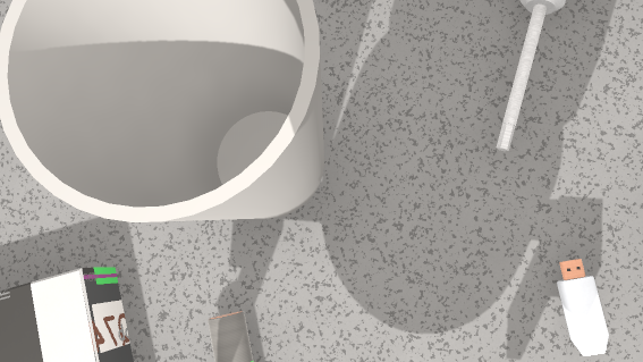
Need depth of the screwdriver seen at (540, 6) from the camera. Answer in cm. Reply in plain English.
The screwdriver seen at (540, 6) sits about 20 centimetres away.
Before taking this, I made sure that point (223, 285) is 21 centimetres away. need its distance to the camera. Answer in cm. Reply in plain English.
21 centimetres, going by the figure you gave.
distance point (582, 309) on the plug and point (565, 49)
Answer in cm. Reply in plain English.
11 centimetres
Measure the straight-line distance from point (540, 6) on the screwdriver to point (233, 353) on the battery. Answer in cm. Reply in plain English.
Straight line: 18 centimetres.
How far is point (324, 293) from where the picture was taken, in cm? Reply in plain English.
The depth is 21 centimetres.
